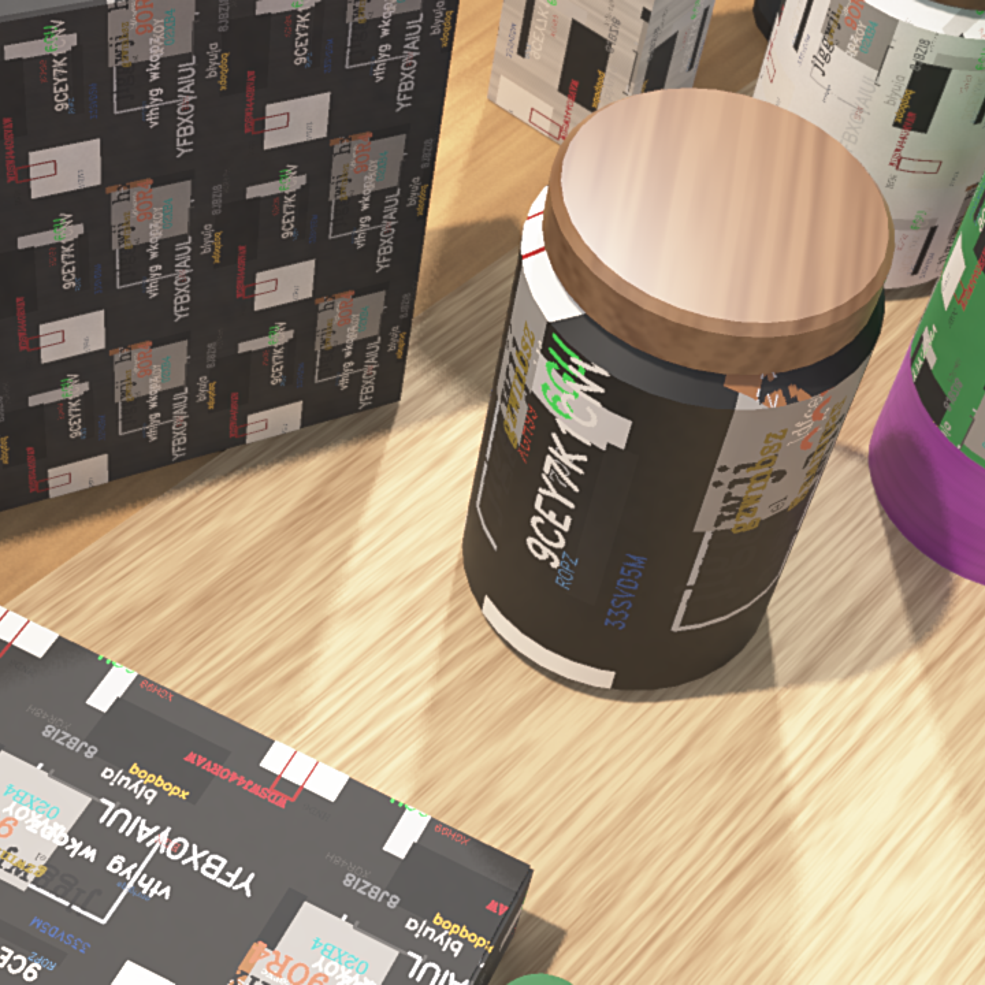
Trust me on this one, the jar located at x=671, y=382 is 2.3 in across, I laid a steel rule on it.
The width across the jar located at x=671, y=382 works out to 2.3 in.
